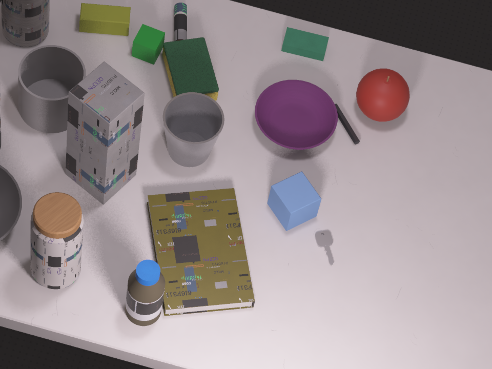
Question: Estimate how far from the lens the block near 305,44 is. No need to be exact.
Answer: 244cm

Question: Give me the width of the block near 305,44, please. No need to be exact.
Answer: 4cm

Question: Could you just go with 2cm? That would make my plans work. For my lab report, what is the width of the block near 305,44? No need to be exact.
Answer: 4cm

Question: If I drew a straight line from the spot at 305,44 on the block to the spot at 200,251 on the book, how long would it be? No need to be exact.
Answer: 37cm

